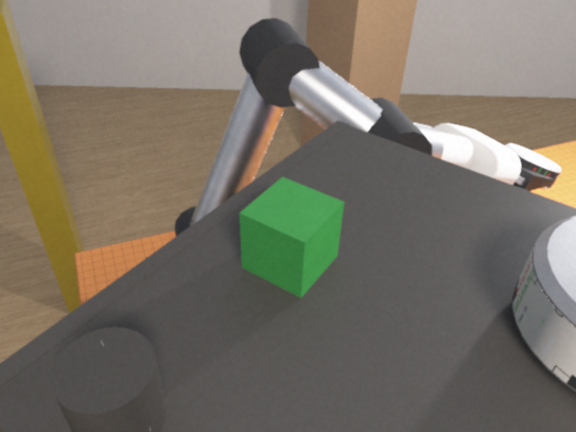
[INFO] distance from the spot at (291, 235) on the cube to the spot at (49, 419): 11.2 centimetres
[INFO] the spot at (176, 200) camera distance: 233.1 centimetres
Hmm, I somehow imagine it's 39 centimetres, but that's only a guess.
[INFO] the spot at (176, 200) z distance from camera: 233.1 centimetres
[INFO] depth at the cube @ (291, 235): 21.1 centimetres
